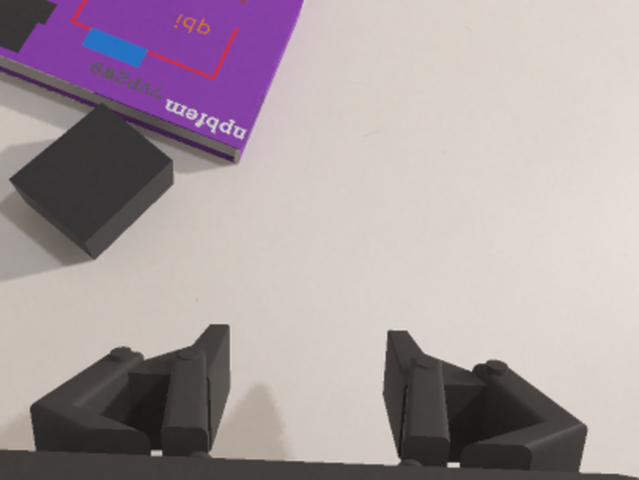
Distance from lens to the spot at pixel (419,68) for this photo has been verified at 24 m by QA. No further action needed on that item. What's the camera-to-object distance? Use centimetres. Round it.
24 m can't be right. It looks like about 24 cm.
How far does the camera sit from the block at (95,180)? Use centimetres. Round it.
17 cm
